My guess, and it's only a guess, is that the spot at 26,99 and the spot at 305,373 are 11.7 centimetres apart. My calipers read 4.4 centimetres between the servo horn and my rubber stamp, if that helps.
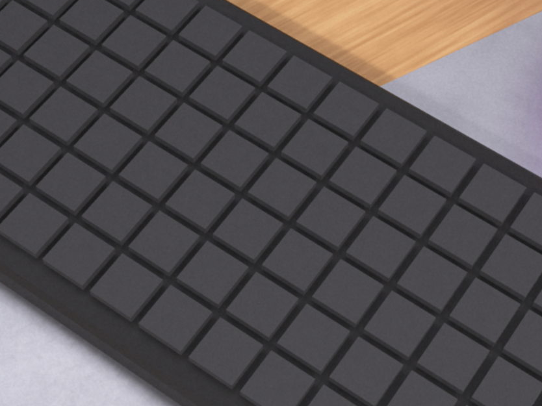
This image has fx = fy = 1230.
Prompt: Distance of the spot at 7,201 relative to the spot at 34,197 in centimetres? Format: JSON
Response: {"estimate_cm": 0.9}

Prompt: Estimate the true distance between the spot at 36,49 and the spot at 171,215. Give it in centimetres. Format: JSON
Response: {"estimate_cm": 8.1}

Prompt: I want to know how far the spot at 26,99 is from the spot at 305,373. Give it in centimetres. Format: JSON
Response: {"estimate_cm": 13.5}

